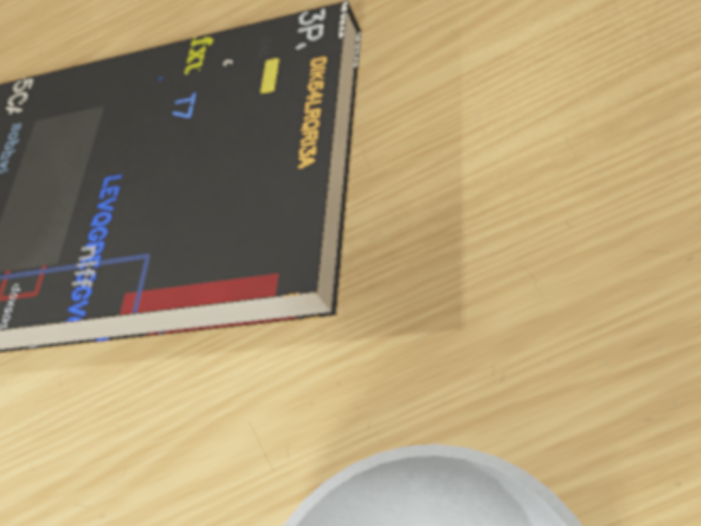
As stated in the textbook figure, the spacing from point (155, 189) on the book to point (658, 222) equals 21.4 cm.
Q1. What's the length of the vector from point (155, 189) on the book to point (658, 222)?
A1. 21.4 cm

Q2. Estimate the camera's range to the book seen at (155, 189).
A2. 36.2 cm

